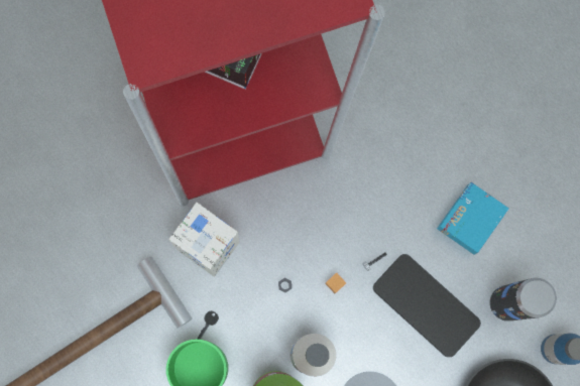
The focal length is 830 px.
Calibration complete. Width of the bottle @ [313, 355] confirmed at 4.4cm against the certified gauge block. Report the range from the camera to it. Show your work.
Actual size = 4.4 cm (given)
Opposite edges: (297, 339), (329, 370)
Size in the image = √((329 - 297)² + (370 - 339)²) = 45 px
Distance from the camera = focal length × actual size / size in the image = 830 × 4.4 / 45 = 81.2 cm
